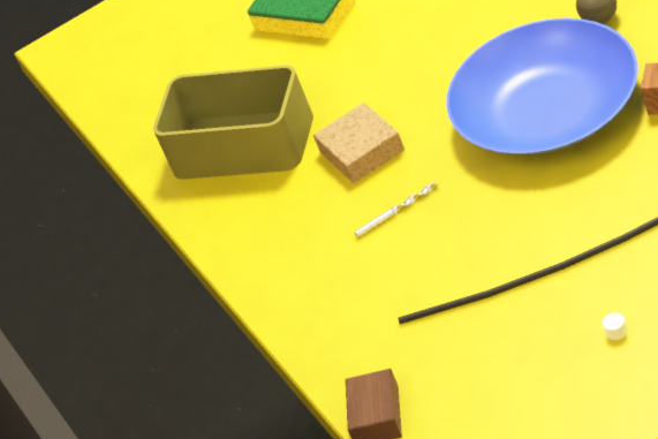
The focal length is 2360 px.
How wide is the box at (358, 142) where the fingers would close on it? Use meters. Approximately 0.07 metres.
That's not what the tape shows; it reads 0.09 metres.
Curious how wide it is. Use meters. 0.09 metres.
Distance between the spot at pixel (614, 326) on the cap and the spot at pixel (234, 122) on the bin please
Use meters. Approximately 0.71 metres.
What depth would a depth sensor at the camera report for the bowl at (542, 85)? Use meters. Approximately 3.08 metres.
